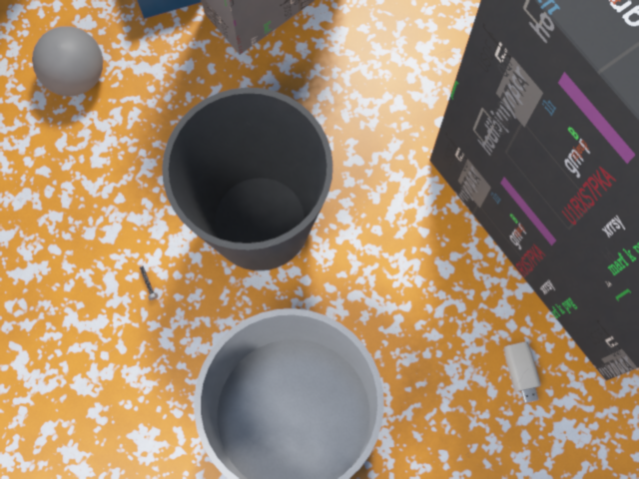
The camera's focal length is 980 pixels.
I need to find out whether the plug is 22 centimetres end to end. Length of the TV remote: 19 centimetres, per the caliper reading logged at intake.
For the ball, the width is 4 centimetres.
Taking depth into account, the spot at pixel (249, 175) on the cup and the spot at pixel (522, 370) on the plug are 19 centimetres apart.
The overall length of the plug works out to 3 centimetres.
